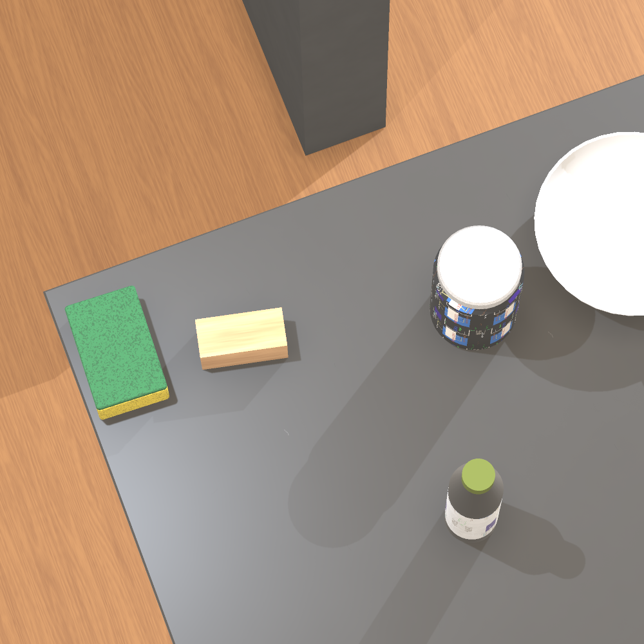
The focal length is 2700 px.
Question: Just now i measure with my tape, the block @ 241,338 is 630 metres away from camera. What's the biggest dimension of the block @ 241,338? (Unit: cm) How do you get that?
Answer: 630 metres can't be right, so I'll go by the picture.
Distance ≈ 260.7 cm
Edges: (198, 344), (285, 332)
Size in pixels = √((285 − 198)² + (344 − 332)²) = 88 px
True size = distance × size in pixels ÷ focal length = 260.7 × 88 ÷ 2700 = 8.5 cm
